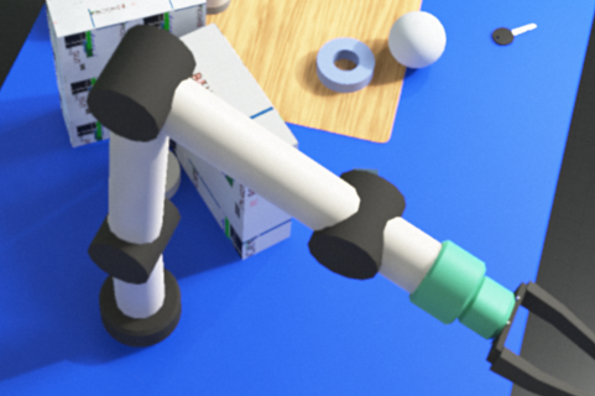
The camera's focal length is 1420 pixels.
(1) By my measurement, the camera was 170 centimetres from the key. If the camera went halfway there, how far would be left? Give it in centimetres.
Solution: 85
